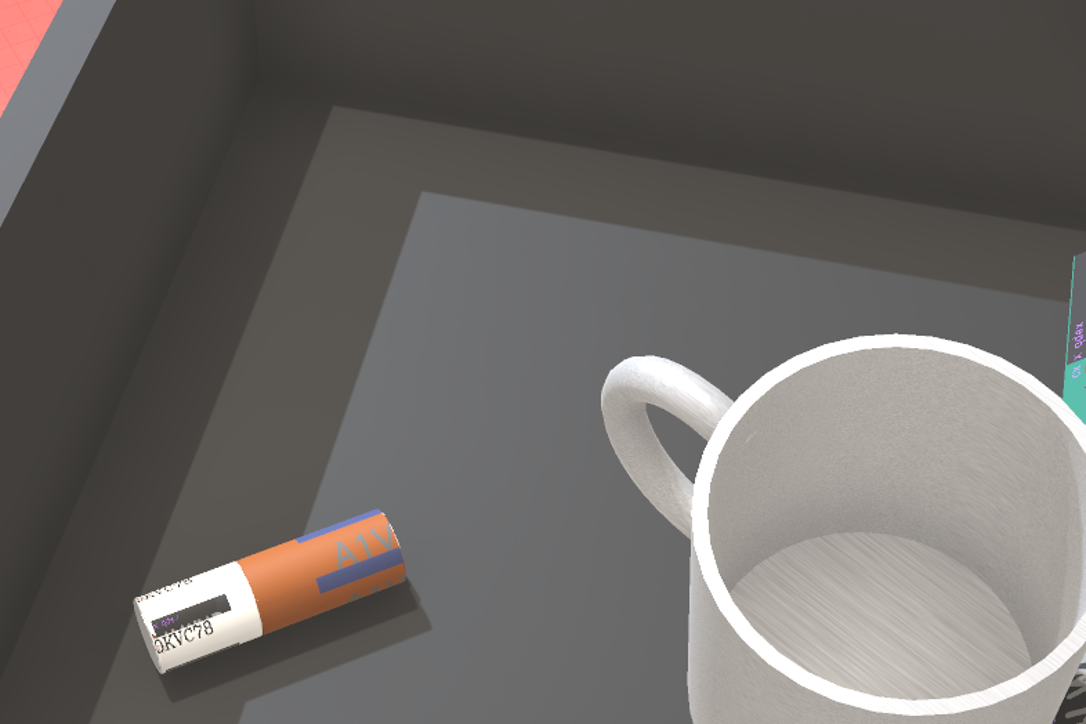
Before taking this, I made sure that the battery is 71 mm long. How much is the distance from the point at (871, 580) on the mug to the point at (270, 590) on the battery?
156 mm.
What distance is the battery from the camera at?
544 mm.
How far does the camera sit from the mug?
488 mm.
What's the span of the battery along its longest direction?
71 mm.
